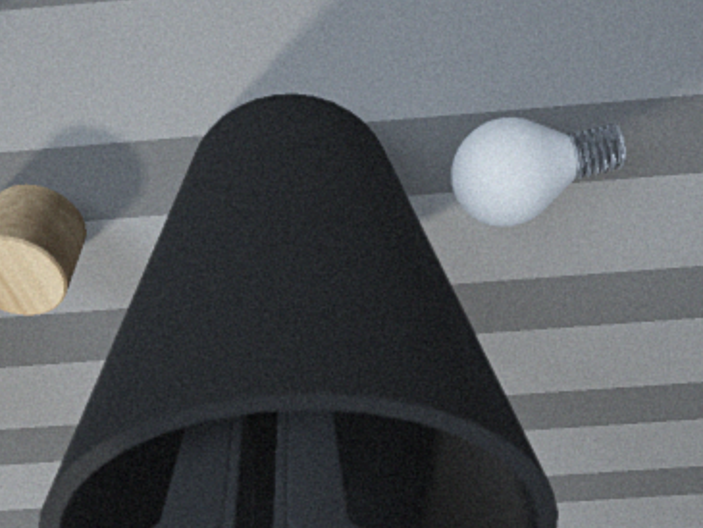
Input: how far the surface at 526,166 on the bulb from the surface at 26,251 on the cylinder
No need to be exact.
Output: approx. 13 centimeters
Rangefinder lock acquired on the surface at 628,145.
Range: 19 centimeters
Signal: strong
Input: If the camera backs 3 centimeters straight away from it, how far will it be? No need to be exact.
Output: 22 centimeters
